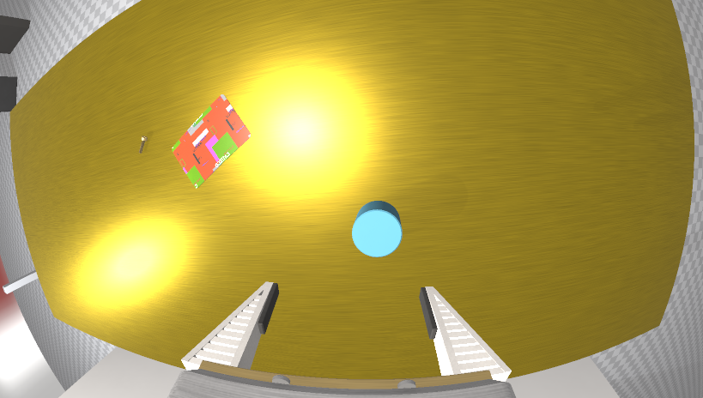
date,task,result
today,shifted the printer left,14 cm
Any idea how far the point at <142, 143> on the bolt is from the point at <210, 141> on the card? 10 cm
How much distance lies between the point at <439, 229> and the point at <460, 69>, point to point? 14 cm
